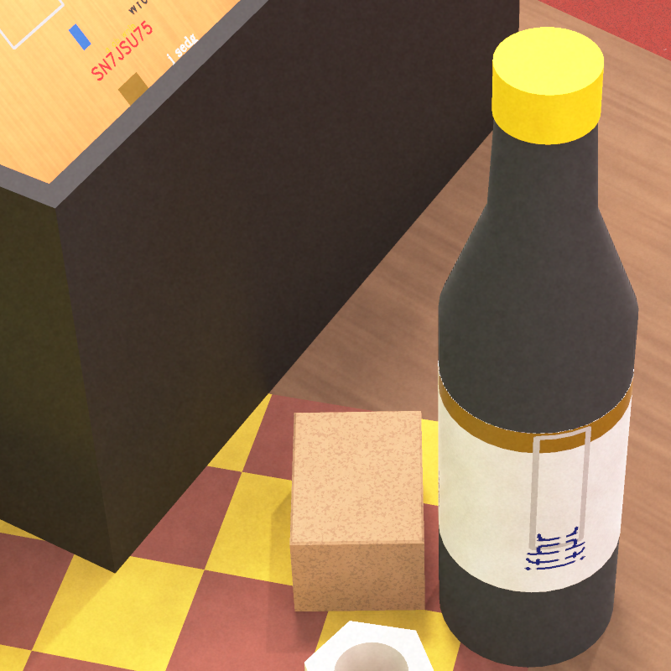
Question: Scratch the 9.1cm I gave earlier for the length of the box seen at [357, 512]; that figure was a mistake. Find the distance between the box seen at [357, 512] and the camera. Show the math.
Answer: Real size ≈ 6.9 cm
Edge pixels: (355, 412), (357, 610)
Apparent size = √((357 - 355)² + (610 - 412)²) = 198 px
Focal length ≈ 2210 px
Depth = focal length × real size / apparent size = 2210 × 6.9 / 198 = 77.0 cm
